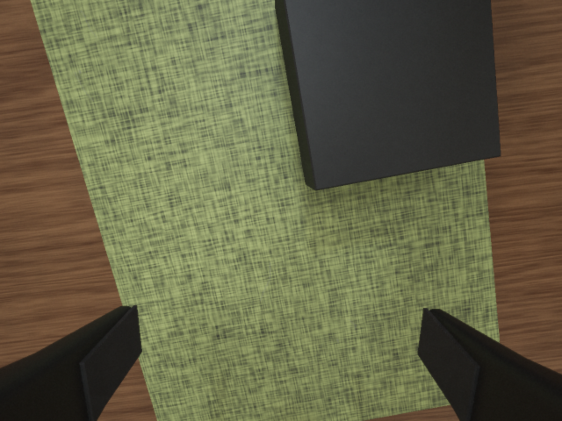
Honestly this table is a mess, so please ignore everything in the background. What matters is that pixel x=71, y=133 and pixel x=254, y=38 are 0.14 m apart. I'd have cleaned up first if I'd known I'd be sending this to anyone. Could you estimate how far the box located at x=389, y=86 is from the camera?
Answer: 0.14 m.
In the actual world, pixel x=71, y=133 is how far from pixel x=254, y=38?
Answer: 0.14 m.
